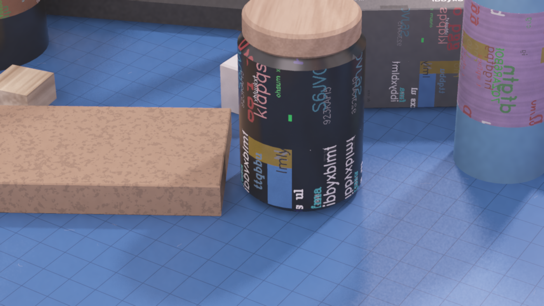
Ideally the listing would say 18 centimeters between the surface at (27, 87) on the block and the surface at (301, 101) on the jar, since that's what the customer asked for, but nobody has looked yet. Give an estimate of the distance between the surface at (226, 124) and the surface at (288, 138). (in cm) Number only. 8.7
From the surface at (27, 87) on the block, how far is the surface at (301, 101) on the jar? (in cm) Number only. 22.9
